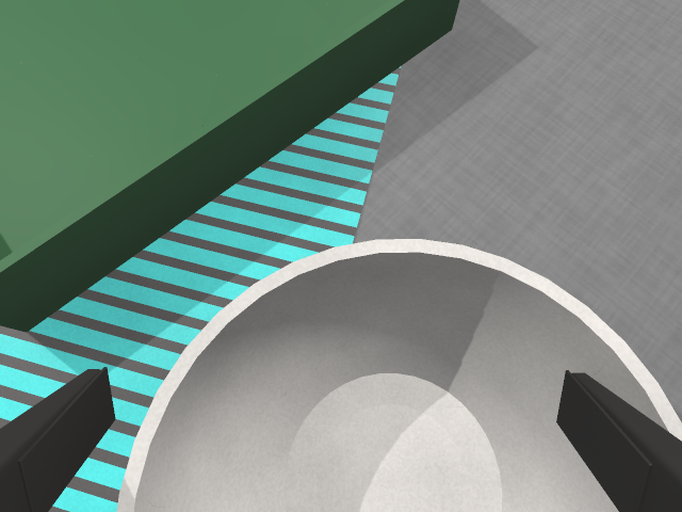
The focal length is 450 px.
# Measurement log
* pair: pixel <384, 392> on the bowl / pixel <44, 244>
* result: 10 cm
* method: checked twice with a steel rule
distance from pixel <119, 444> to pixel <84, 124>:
11 cm.
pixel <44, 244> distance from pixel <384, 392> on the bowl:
10 cm.
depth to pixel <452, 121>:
17 cm.
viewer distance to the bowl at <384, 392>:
13 cm.
